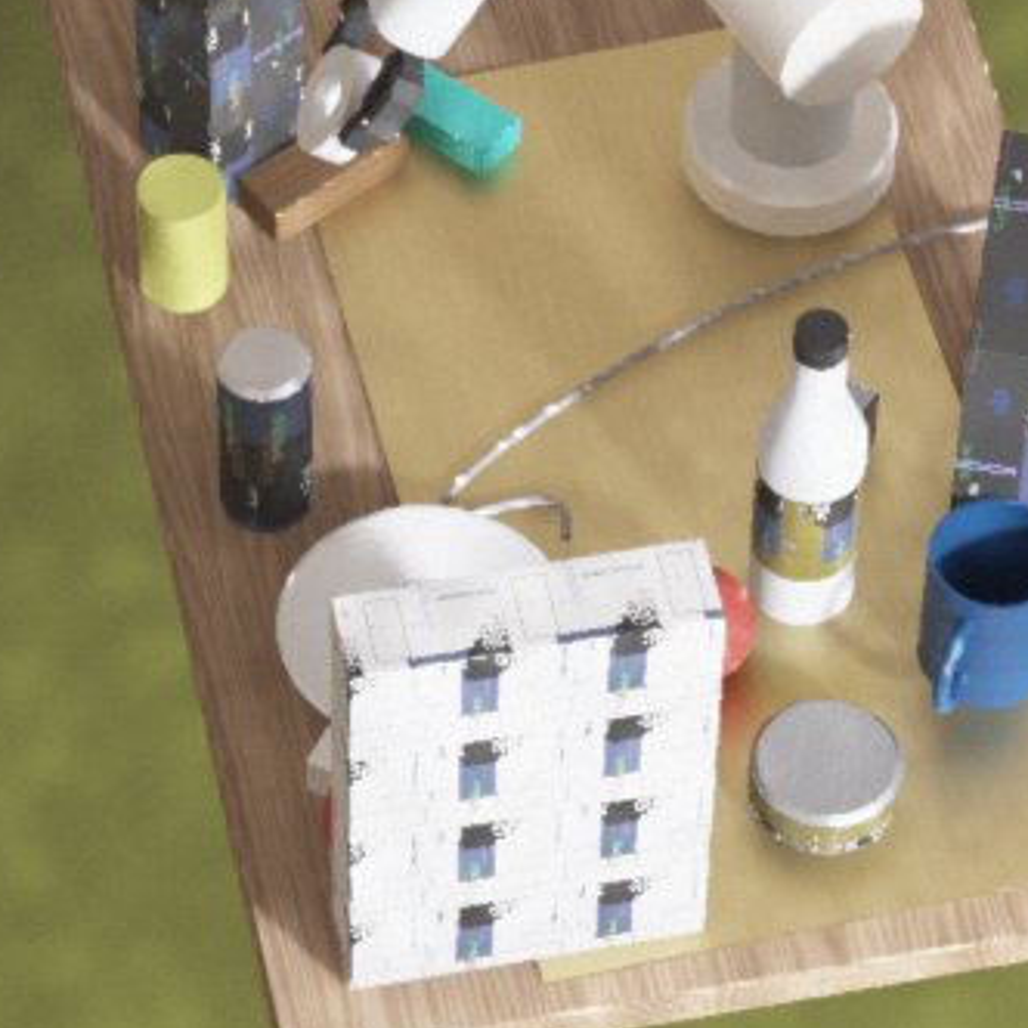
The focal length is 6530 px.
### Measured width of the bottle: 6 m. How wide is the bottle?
That 6 m doesn't fit this picture. I'd estimate 6 centimeters.

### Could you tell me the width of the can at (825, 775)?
roughly 8 centimeters

